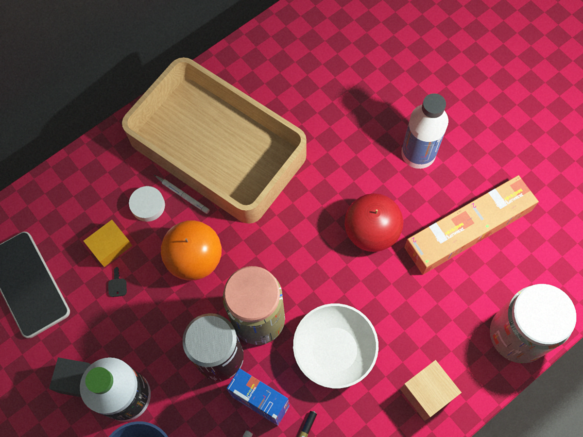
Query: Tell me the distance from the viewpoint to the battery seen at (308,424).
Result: 99.3 centimetres
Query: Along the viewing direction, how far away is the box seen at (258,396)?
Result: 93 centimetres
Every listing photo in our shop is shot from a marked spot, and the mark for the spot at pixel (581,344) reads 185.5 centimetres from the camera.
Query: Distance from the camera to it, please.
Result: 185.5 centimetres
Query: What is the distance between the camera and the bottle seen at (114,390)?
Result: 90.3 centimetres
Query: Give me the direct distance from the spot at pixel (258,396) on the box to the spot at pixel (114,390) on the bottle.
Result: 17.3 centimetres
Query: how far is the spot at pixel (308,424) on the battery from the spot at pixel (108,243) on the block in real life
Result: 37.4 centimetres
